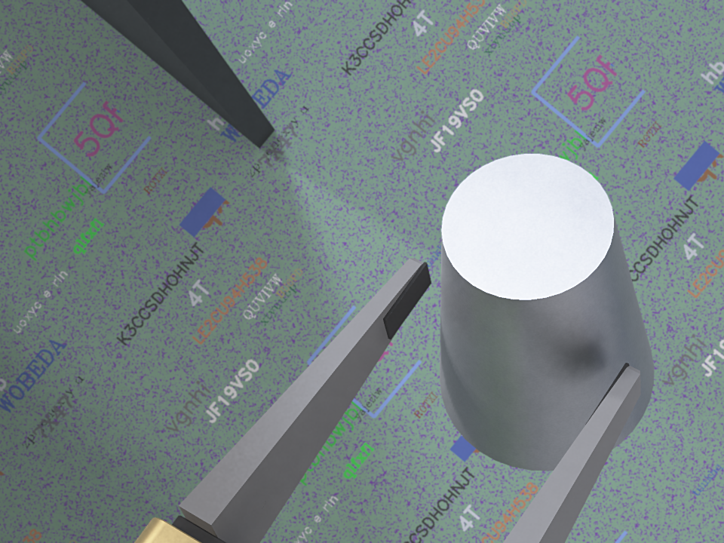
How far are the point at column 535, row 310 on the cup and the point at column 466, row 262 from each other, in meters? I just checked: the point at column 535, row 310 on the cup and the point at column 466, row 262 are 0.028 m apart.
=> 0.028
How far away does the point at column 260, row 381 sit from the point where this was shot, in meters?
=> 1.656
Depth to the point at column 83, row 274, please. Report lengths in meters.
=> 1.663
